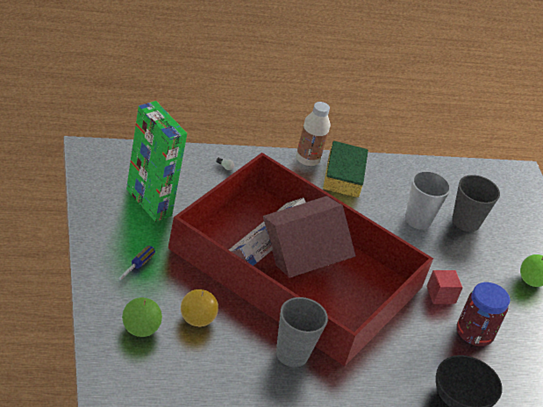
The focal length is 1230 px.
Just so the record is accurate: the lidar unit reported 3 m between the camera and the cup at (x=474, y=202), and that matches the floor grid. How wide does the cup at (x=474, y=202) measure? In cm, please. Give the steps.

Depth ≈ 300.0 cm (given)
Edges: (455, 200), (492, 207)
Span in the image = √((492 - 455)² + (207 - 200)²) = 38 px
Physical span = depth × span in the image / focal length = 300.0 × 38 / 1230 = 9.3 cm
